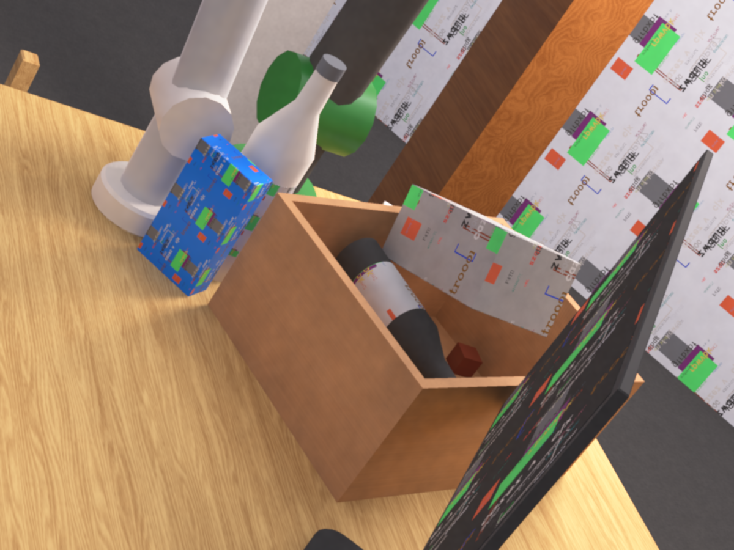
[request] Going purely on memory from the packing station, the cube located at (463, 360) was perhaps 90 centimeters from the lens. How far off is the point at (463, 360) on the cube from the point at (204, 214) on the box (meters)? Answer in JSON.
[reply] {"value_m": 0.41}
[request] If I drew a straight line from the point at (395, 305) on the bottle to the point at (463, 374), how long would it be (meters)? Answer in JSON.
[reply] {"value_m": 0.25}
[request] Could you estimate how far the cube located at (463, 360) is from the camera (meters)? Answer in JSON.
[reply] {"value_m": 1.7}
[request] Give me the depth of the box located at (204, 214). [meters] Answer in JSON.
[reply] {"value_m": 1.49}
